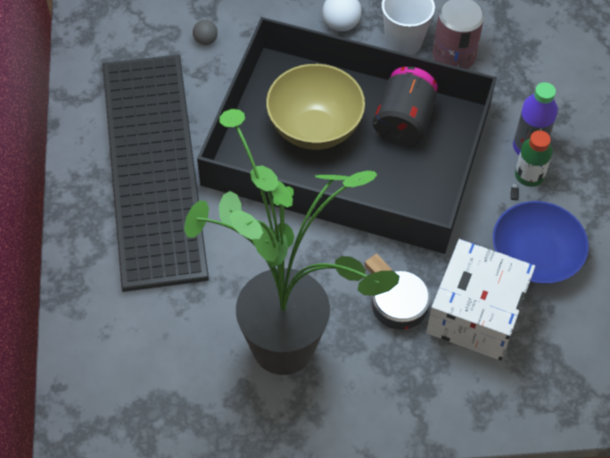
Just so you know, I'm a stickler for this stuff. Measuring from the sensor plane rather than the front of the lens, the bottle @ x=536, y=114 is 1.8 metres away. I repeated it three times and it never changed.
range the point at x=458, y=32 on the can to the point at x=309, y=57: 0.25 metres
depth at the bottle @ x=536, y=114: 1.8 metres
